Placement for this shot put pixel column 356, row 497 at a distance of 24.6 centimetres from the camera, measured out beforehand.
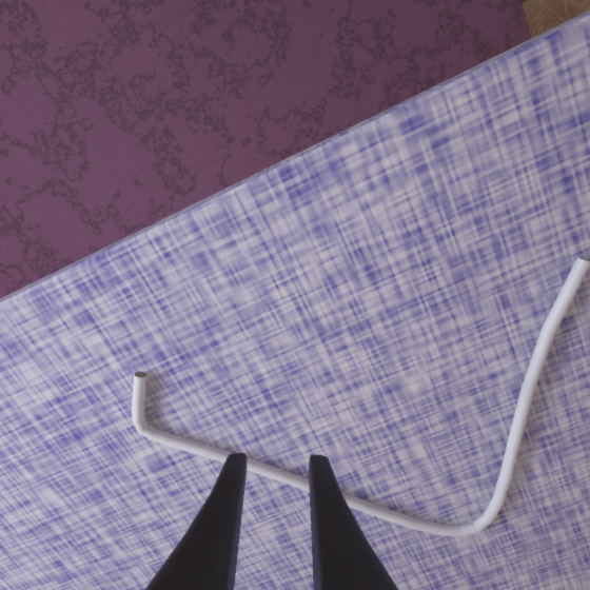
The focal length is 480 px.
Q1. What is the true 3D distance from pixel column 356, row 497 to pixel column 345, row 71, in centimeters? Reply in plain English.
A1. A string stretched from pixel column 356, row 497 to pixel column 345, row 71 would measure 71 centimetres.

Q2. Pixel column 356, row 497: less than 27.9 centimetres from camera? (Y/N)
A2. Y

